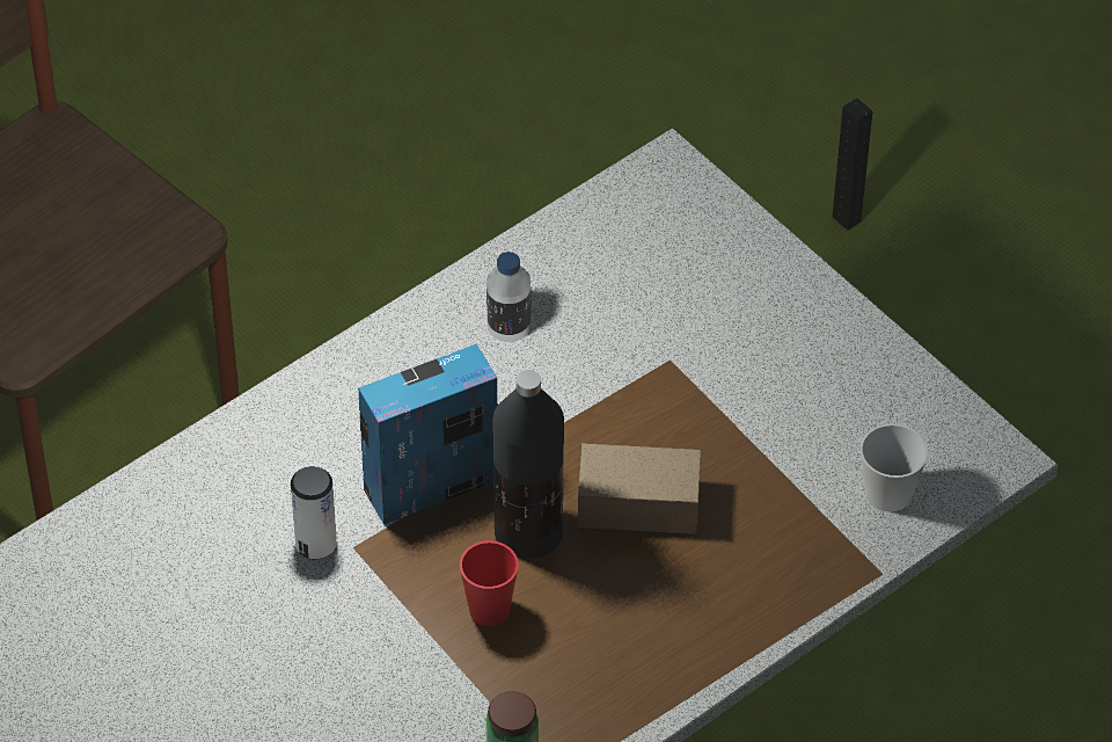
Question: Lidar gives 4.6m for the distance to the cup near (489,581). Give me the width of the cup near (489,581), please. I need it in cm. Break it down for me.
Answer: Distance = 460.0 cm (your figure)
Opposite edges: (463, 583), (514, 583)
Apparent size = 514 - 463 = 51 px
Focal length: about 3710 px
Actual size = distance * apparent size / focal length = 460.0 * 51 / 3710 = 6.3 cm
